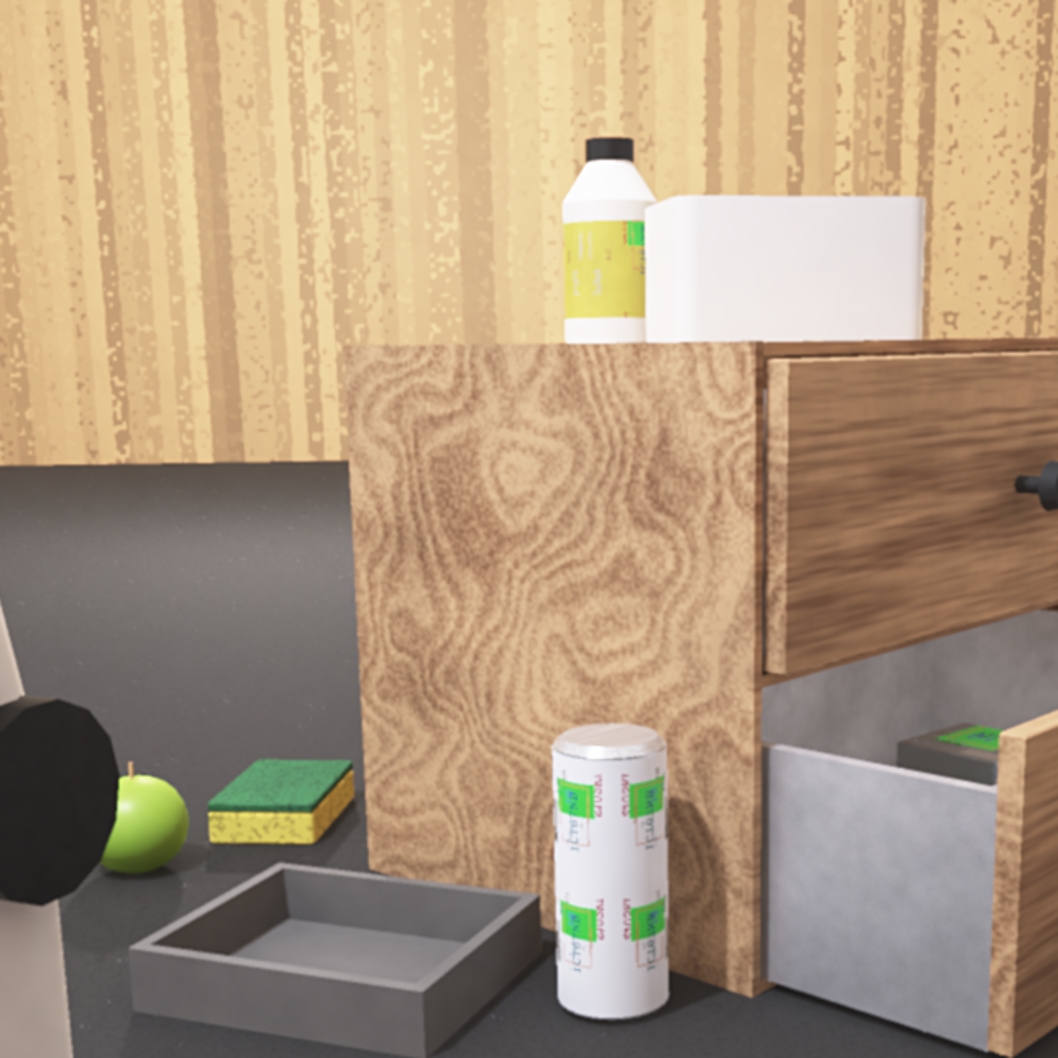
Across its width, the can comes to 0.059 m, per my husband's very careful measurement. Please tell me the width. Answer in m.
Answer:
0.059
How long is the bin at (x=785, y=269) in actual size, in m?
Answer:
0.172
